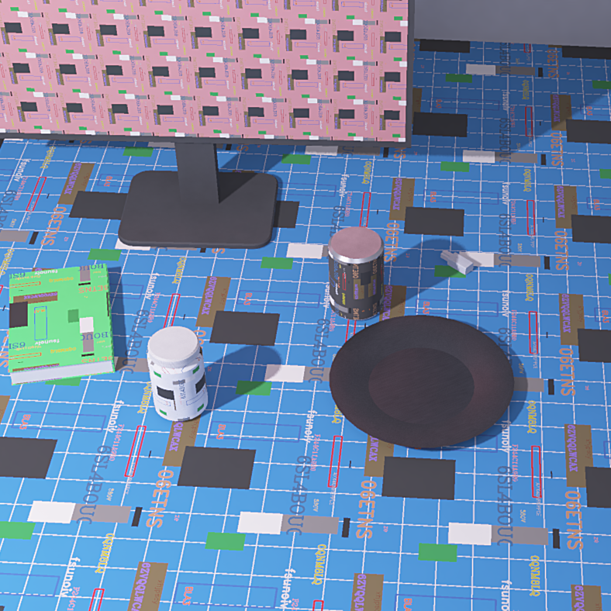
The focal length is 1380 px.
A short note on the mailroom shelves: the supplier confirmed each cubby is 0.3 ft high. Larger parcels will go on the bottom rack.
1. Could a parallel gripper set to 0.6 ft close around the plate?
no
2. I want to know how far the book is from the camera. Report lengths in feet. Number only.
6
